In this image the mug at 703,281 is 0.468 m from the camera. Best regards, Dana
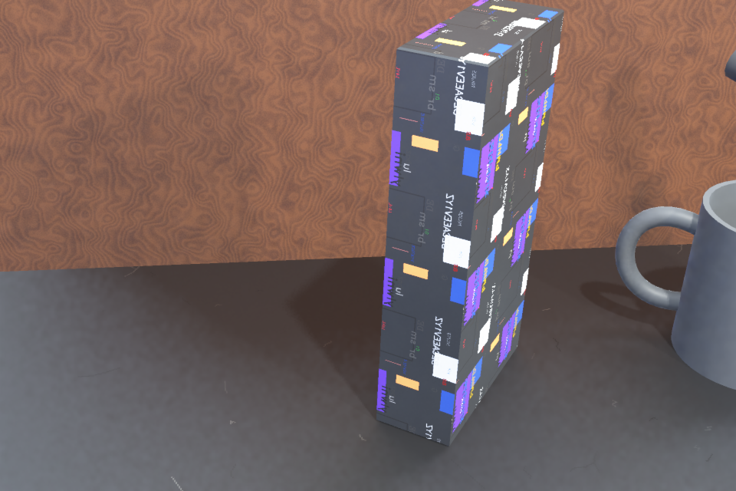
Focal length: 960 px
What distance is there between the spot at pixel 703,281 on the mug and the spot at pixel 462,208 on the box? Straight line: 0.163 m.
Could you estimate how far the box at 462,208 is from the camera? The depth is 0.371 m.
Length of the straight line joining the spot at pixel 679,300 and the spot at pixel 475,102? 0.21 m
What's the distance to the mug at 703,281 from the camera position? 0.468 m from the camera.
